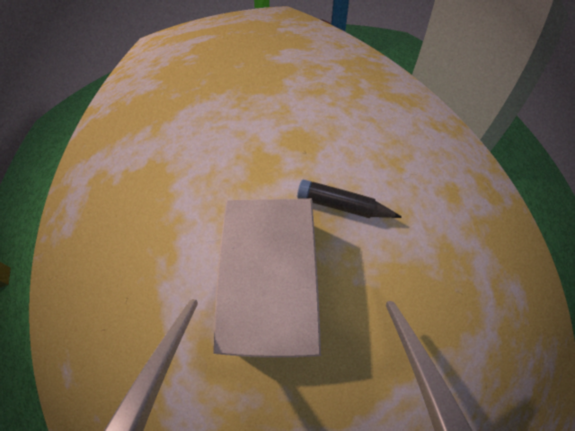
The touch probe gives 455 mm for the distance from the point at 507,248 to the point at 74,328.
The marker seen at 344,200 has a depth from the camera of 173 mm.
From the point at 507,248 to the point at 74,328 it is 455 mm.
